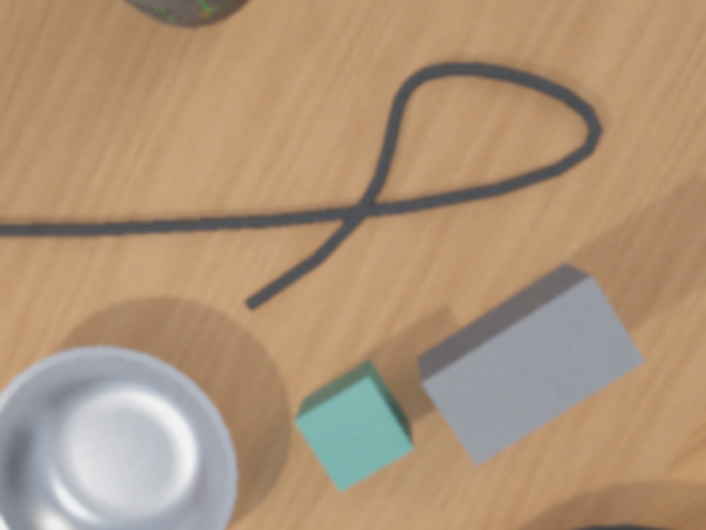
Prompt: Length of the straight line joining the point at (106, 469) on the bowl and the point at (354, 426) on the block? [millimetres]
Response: 101

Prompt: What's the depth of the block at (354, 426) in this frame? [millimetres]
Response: 286

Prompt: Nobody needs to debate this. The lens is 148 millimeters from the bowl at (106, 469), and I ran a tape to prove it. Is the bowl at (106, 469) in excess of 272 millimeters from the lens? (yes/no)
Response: no

